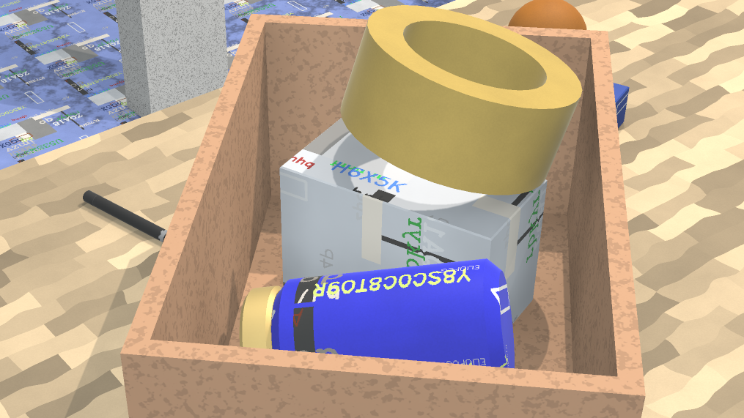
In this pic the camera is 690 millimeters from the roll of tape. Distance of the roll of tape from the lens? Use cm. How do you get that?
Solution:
Distance from the camera ≈ 69.0 cm (given)
So the depth is 69.0 cm.
